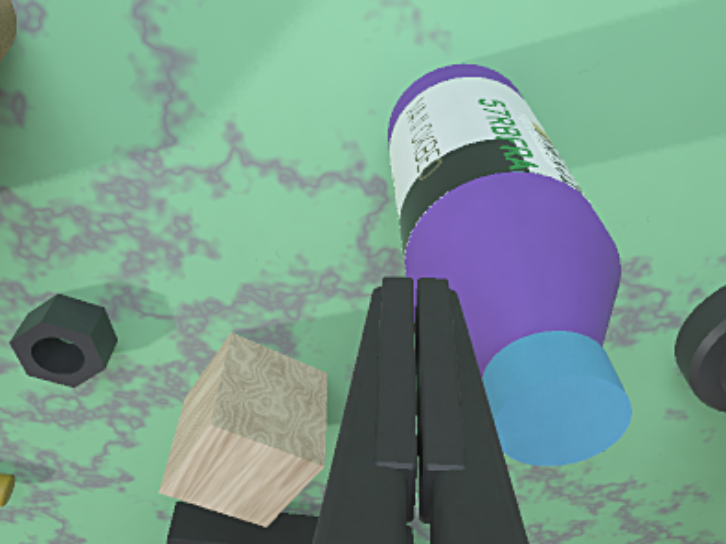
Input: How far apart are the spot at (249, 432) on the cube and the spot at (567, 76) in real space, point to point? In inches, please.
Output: Around 8.1 in.
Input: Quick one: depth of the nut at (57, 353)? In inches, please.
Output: Around 12.3 in.
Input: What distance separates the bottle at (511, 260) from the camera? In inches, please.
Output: Around 5.8 in.
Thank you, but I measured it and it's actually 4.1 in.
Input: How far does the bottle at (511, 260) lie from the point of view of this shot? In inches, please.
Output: 4.1 in.
